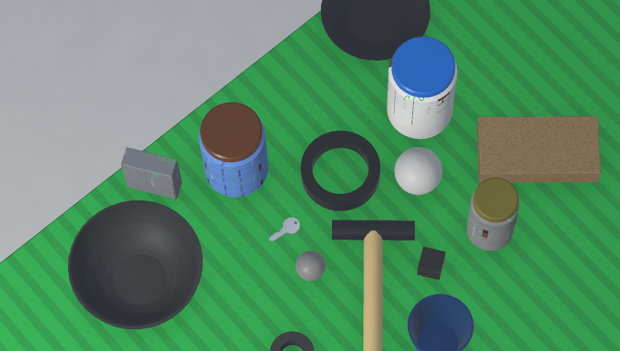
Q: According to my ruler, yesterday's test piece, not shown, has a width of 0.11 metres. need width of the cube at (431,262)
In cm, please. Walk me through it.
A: Depth ≈ 257.7 cm
Endpoints: (420, 260), (442, 266)
Size in the image = √((442 − 420)² + (266 − 260)²) = 23 px
Focal length ≈ 1970 px
True size = depth × size in the image / focal length = 257.7 × 23 / 1970 = 3.0 cm
